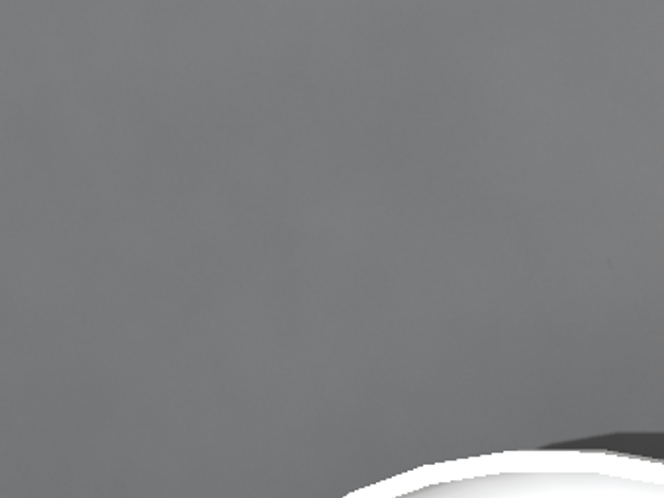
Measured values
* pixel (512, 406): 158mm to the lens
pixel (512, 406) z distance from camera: 158mm.
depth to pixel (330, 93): 163mm.
